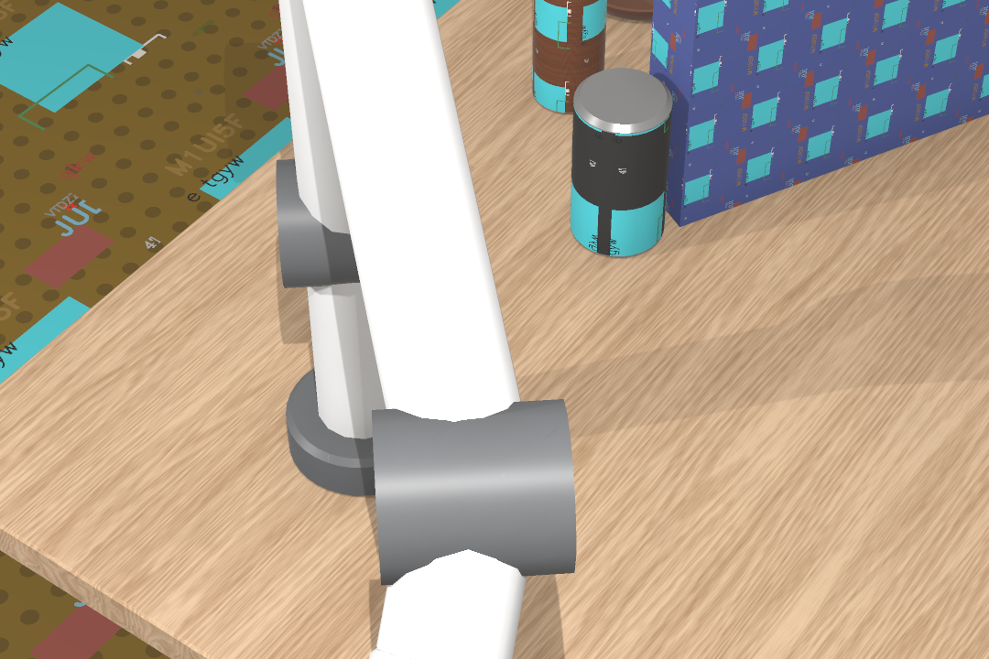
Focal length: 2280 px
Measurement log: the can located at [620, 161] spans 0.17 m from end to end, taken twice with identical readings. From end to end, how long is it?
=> 0.17 m
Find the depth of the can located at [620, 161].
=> 1.95 m
